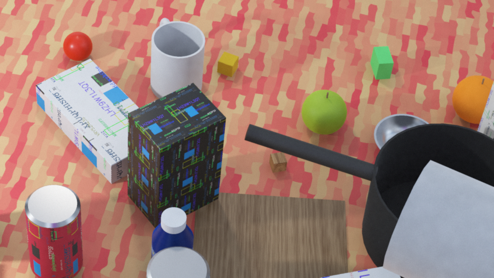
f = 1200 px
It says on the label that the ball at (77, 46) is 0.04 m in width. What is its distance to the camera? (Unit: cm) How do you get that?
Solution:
Real size = 4.0 cm (from the question)
Endpoints: (63, 46), (92, 46)
Size in the image = 92 − 63 = 29 px
Distance from the camera = focal length × real size / size in the image = 1200 × 4.0 / 29 = 165.5 cm
